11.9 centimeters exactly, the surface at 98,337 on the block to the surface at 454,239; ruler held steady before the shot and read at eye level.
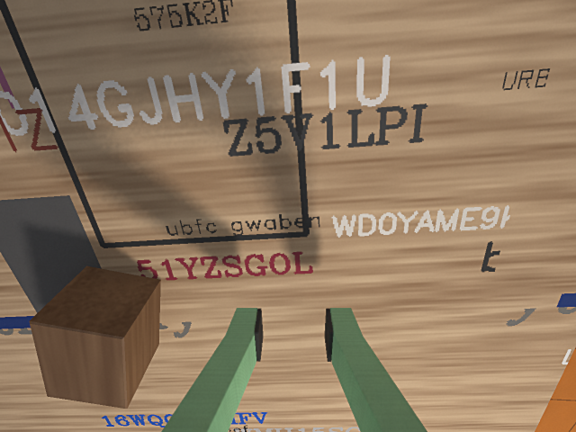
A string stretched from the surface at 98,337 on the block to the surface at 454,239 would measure 11.9 centimeters.
